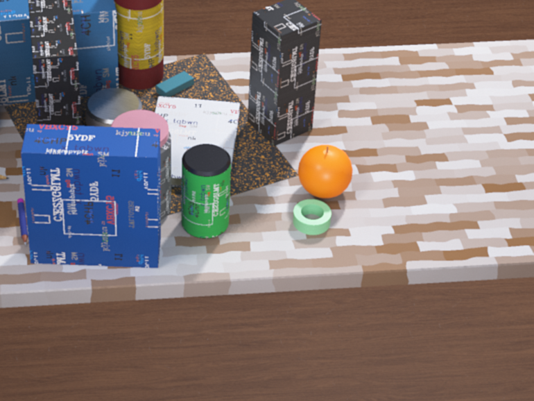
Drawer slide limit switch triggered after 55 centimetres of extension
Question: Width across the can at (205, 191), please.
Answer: 6 centimetres

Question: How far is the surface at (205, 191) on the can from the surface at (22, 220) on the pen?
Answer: 27 centimetres

